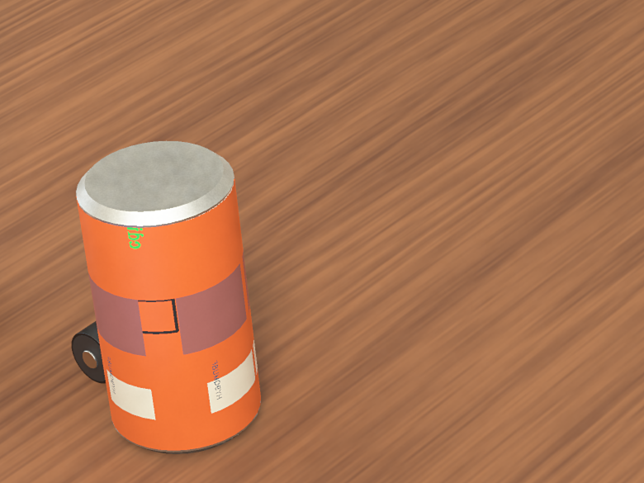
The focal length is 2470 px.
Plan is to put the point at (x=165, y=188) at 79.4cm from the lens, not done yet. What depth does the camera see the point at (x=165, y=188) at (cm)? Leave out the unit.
101.3
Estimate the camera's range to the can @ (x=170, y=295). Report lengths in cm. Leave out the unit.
101.5
